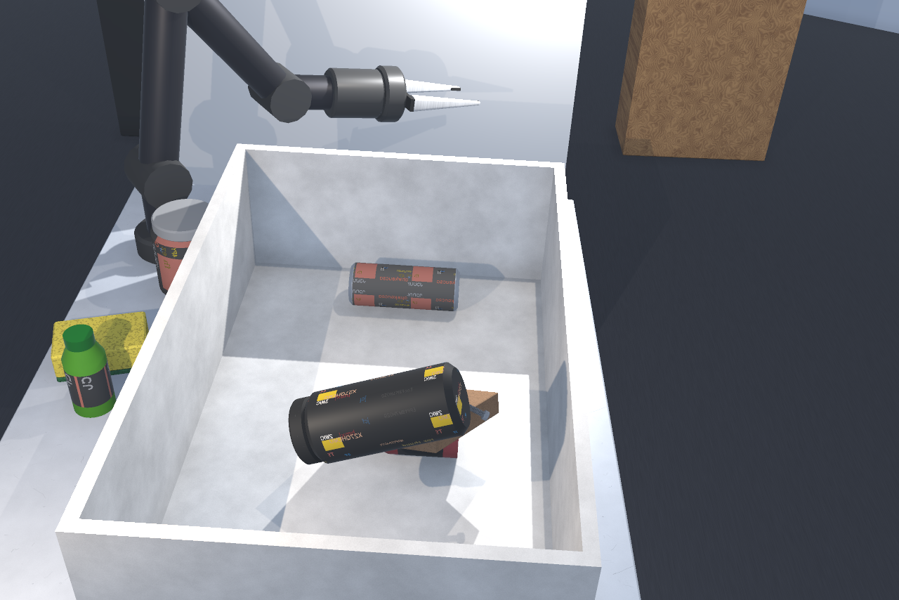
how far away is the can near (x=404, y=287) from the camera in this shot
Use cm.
118.3 cm.
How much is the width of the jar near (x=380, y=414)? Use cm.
6.3 cm.
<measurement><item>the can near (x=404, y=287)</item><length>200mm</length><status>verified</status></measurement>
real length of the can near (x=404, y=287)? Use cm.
20 cm.
